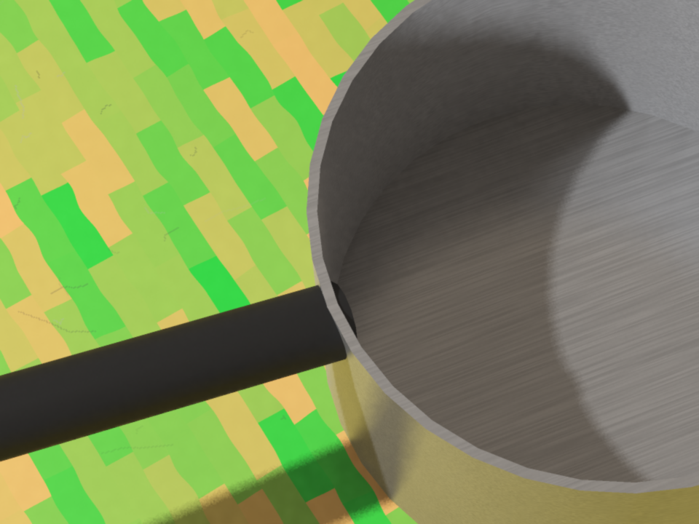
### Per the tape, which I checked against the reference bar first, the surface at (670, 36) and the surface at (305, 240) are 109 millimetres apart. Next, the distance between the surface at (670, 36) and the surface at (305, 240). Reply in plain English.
109 millimetres, going by the figure you gave.

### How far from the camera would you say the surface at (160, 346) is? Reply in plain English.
504 millimetres from the camera.

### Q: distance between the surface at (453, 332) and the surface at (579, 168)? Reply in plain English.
I get 58 millimetres.

